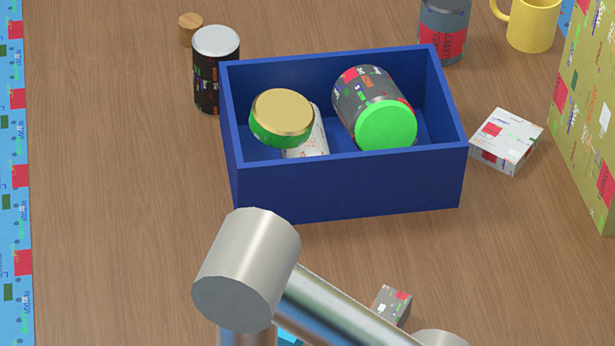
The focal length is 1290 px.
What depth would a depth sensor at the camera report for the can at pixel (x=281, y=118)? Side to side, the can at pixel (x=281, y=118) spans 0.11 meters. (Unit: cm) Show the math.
True size ≈ 11.0 cm (given)
Opposite edges: (251, 111), (312, 126)
Size in the image = √((312 − 251)² + (126 − 111)²) = 63 px
Depth = focal length × true size ÷ size in the image = 1290 × 11.0 ÷ 63 = 225.2 cm
